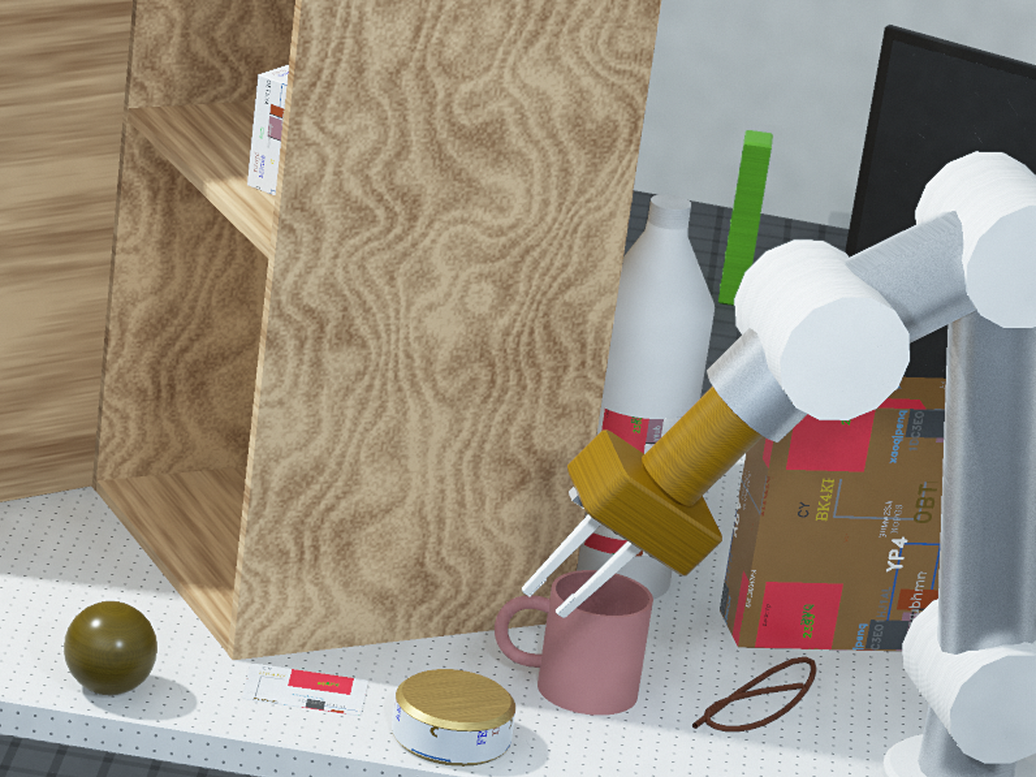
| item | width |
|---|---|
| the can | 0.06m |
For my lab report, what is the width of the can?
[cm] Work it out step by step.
Actual size = 6.0 cm (given)
There's nothing to calculate: the width is 6.0 cm.
